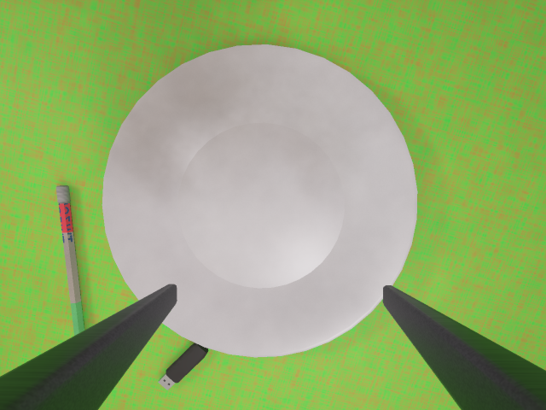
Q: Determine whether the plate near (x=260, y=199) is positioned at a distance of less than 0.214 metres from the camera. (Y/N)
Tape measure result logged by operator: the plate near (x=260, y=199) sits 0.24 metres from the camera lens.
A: N
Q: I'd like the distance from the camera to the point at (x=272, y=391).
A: around 0.268 metres
